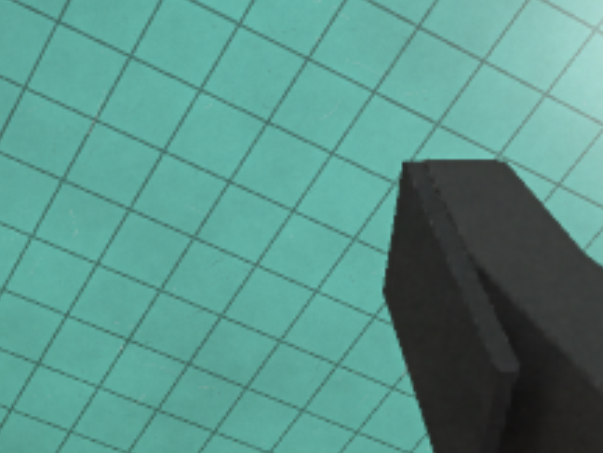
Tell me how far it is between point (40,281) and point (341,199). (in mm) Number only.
121
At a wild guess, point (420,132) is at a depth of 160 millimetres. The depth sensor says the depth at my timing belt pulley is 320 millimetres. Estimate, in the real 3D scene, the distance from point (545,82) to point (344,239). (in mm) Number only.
93
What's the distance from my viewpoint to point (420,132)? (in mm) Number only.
331
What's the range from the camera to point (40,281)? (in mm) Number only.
341
